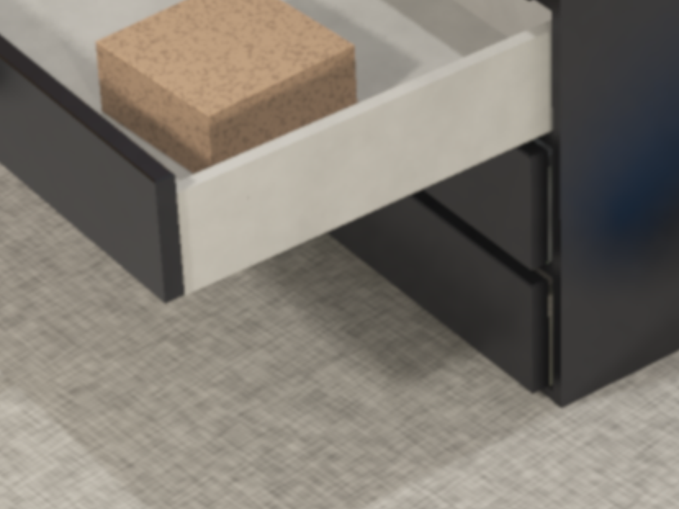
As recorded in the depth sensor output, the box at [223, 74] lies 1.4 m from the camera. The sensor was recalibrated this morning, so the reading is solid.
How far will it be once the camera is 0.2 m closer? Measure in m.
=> That comes to 1.2 m.
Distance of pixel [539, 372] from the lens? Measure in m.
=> The z-distance from the camera to pixel [539, 372] is 1.5 m.
